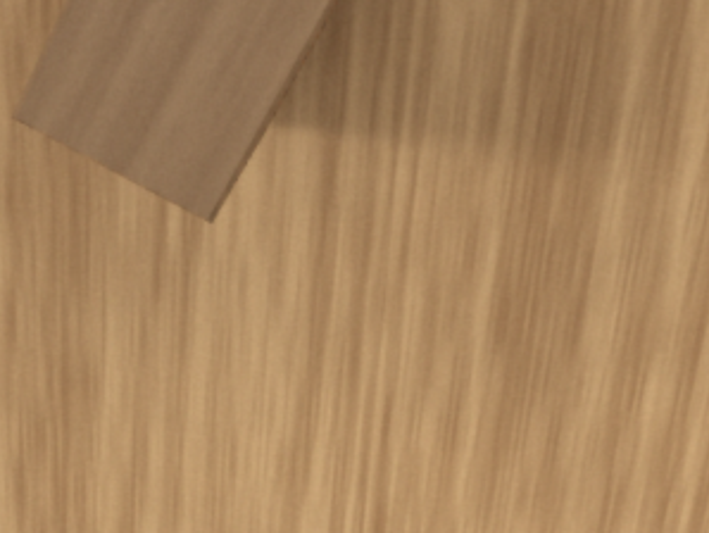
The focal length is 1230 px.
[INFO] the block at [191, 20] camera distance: 4.9 in
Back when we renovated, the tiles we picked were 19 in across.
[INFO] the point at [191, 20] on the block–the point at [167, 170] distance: 0.6 in
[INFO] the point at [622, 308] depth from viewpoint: 6.6 in
